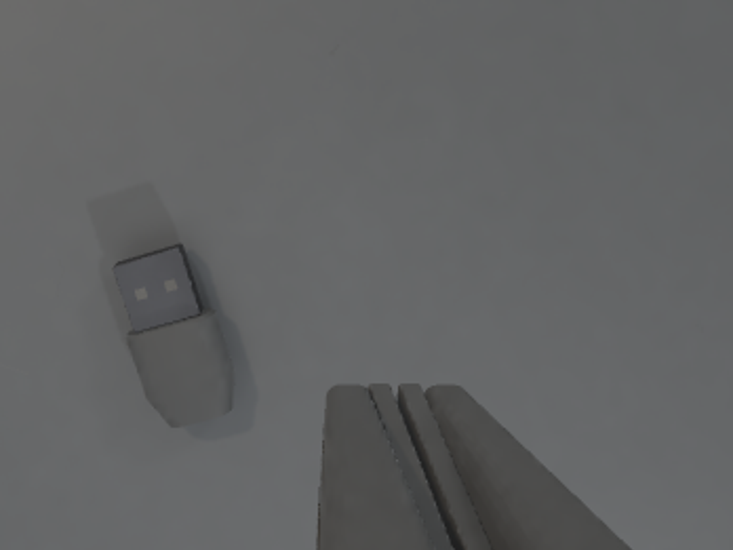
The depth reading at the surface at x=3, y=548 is 190 millimetres.
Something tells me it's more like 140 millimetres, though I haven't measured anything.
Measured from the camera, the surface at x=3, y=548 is 190 millimetres away.
